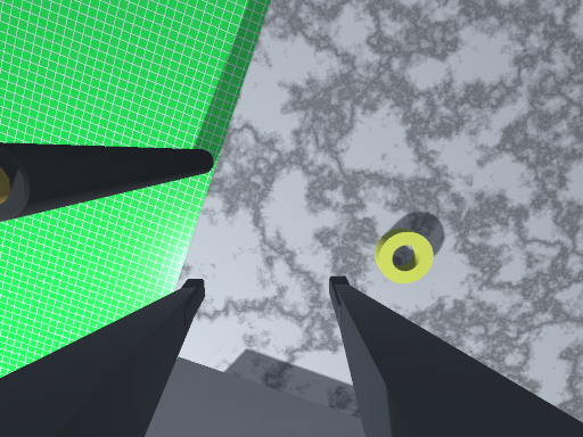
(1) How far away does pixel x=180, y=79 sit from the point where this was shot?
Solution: 1097 mm
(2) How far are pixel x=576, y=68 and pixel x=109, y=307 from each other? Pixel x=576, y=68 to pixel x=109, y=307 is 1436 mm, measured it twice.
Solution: 1436 mm
